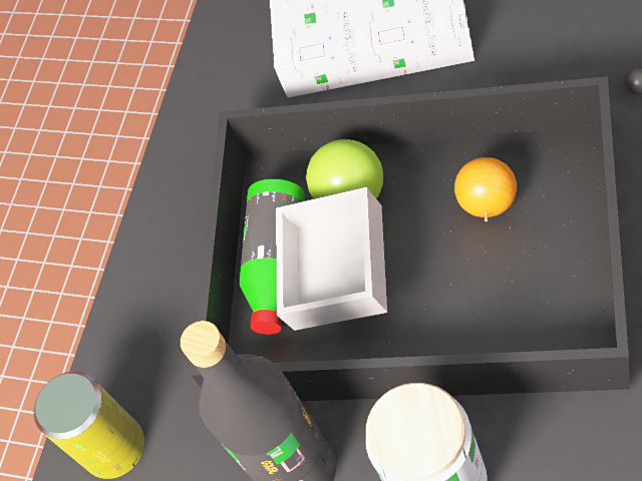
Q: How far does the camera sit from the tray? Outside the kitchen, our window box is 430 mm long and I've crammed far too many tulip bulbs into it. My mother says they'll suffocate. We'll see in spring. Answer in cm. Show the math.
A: Physical size ≈ 10.2 cm
Endpoints: (277, 261), (383, 255)
Size in pixels = √((383 - 277)² + (261 - 255)²) = 106 px
Focal length ≈ 1230 px
Depth = focal length × physical size / size in pixels = 1230 × 10.2 / 106 = 118.4 cm
